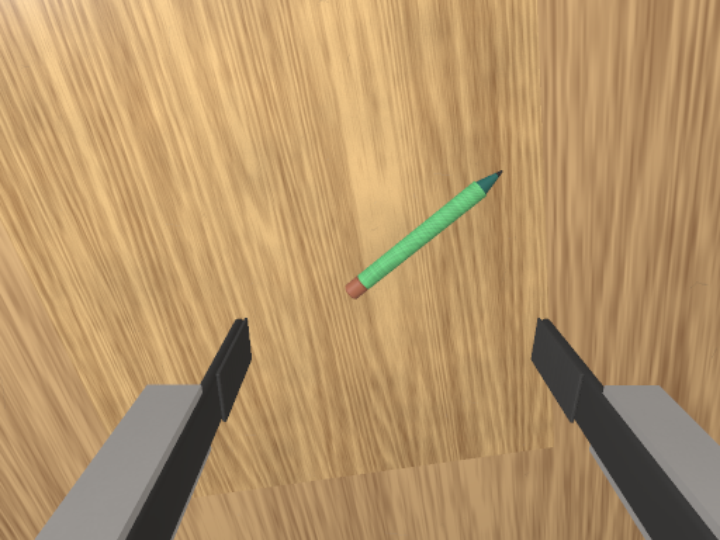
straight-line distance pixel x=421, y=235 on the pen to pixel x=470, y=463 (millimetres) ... 187
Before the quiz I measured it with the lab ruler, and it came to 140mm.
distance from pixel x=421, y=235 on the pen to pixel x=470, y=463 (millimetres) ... 140
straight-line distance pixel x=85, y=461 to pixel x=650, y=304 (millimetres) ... 308
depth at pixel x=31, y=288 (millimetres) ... 213
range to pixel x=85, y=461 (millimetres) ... 252
